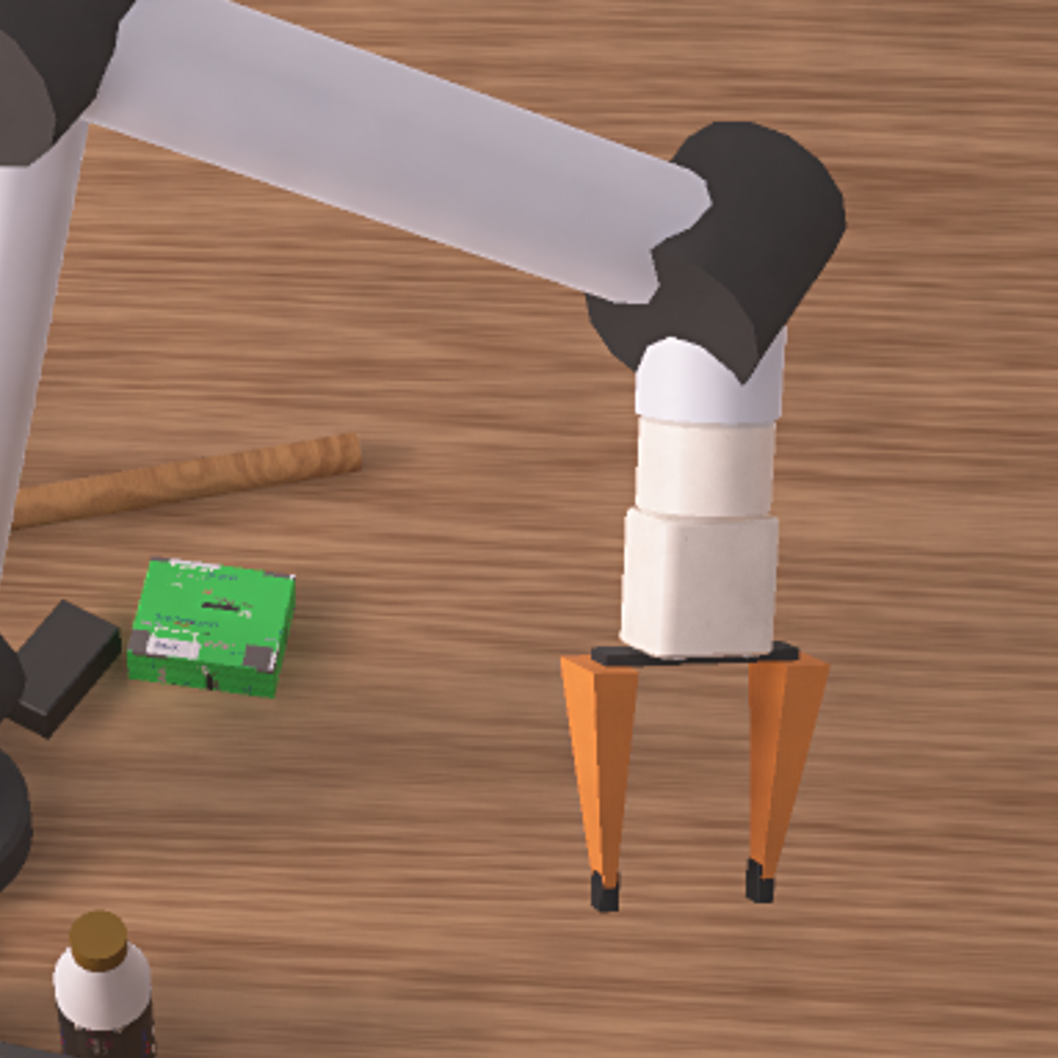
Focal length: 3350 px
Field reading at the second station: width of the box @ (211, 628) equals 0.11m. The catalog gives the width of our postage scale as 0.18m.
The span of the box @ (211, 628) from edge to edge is 0.11m.
